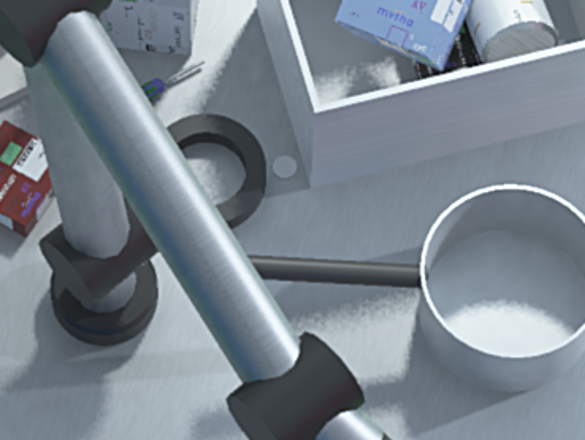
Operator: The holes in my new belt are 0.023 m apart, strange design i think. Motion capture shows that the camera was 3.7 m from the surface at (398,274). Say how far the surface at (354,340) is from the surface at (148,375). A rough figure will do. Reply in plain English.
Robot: The 3D distance between the surface at (354,340) and the surface at (148,375) comes to 0.2 m.
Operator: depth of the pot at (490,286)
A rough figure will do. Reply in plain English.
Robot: The z-distance from the camera to the pot at (490,286) is 3.8 m.
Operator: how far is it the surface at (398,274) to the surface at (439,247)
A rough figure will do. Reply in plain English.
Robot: The direct distance between the surface at (398,274) and the surface at (439,247) works out to 0.1 m.
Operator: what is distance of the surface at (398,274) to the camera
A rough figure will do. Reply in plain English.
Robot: In camera coordinates, the surface at (398,274) has a depth of 3.7 m.
